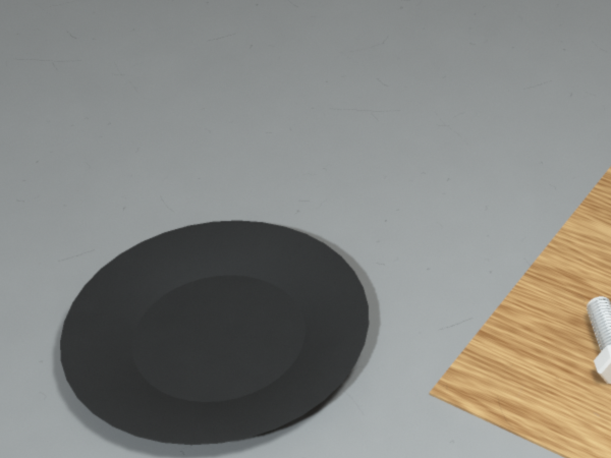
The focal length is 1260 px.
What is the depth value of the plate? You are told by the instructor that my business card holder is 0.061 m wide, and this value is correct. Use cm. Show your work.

True size ≈ 18.8 cm
Opposite edges: (61, 363), (367, 301)
Size in pixels = √((367 - 61)² + (363 - 301)²) = 312 px
Distance from the camera = focal length · true size / size in pixels = 1260 · 18.8 / 312 = 75.9 cm
